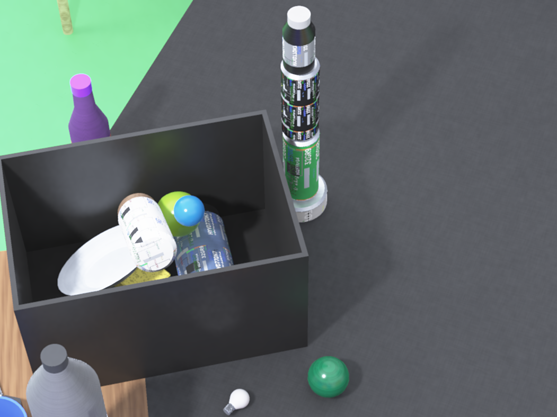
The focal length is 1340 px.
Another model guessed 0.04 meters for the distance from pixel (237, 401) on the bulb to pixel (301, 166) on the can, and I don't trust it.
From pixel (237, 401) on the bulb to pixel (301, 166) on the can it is 0.36 meters.
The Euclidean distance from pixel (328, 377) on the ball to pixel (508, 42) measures 0.76 meters.
